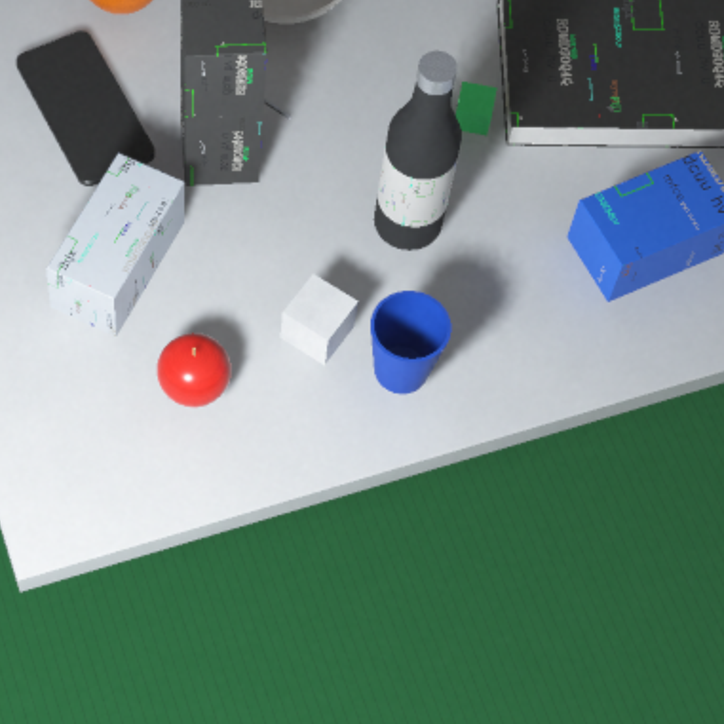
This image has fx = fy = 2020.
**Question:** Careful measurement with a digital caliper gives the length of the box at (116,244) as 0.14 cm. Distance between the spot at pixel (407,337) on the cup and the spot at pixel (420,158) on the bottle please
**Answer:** ~0.16 meters

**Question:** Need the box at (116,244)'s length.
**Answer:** I think there's been a mix-up: it looks like 0.14 meters, not 0.14 cm.

